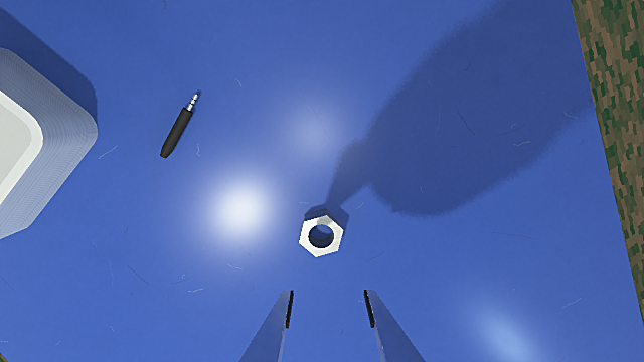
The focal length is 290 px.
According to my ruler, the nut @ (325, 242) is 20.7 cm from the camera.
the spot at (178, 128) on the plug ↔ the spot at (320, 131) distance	9 cm
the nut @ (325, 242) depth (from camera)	20.7 cm
